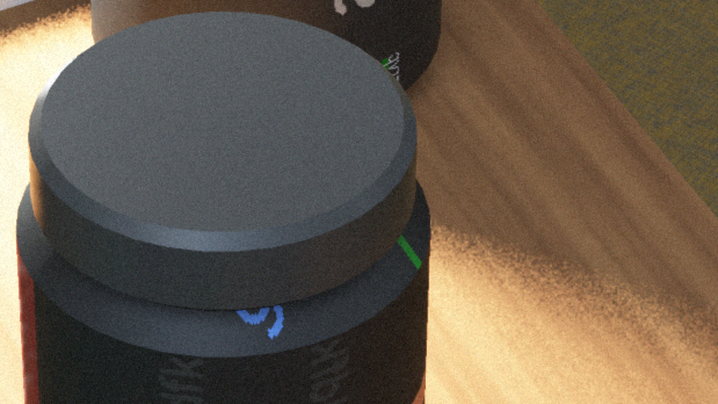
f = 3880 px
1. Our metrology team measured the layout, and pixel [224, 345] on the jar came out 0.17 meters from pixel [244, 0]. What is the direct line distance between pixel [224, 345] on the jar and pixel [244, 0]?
0.17 meters
